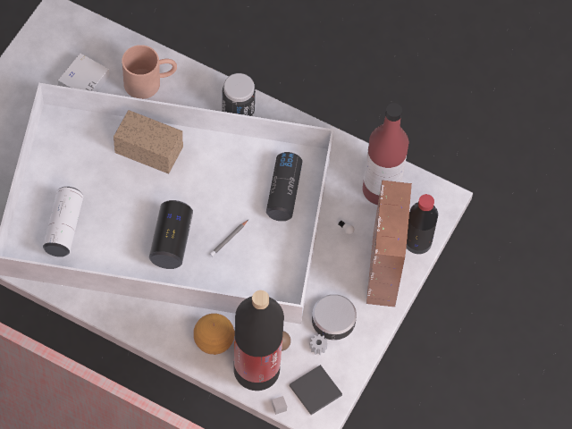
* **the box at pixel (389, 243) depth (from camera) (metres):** 3.44
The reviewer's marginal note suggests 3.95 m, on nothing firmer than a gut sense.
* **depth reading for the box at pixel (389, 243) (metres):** 3.44
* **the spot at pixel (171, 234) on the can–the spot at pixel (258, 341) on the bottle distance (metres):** 0.37
